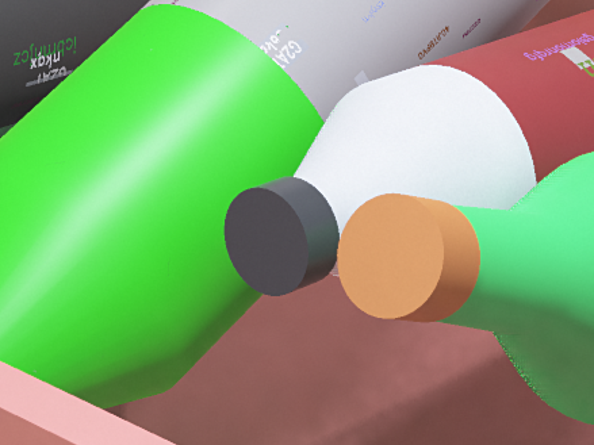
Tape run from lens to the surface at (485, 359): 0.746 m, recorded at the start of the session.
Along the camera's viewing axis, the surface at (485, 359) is 0.746 m out.
